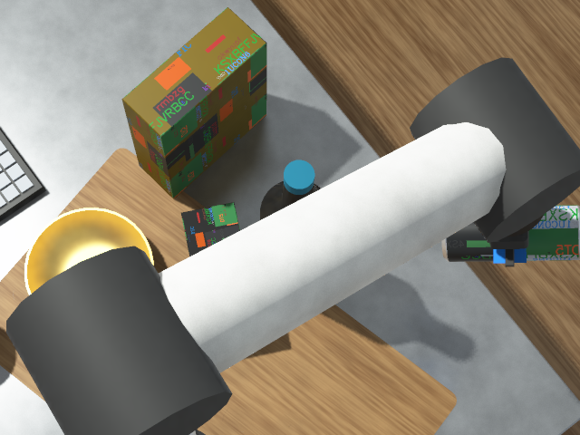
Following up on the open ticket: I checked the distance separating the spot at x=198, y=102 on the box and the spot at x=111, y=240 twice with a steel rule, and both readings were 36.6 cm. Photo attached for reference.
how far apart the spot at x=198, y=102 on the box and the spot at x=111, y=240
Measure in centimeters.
36.6
